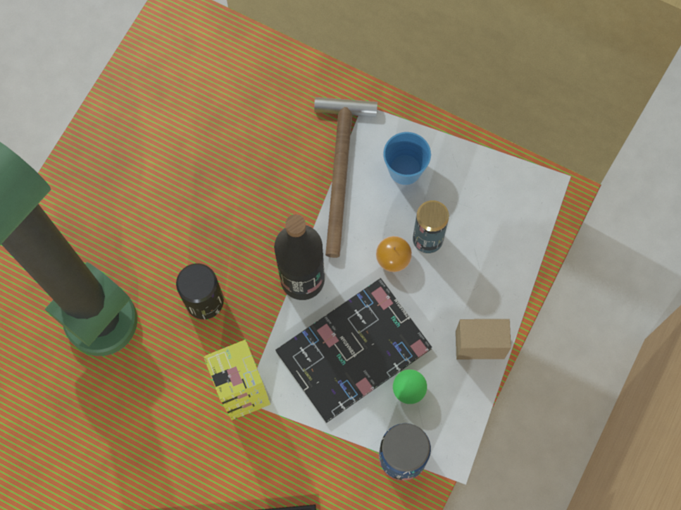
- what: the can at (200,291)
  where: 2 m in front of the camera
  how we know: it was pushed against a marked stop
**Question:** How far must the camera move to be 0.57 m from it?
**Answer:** 1.43 m

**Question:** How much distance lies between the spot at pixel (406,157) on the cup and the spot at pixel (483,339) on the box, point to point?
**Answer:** 0.38 m

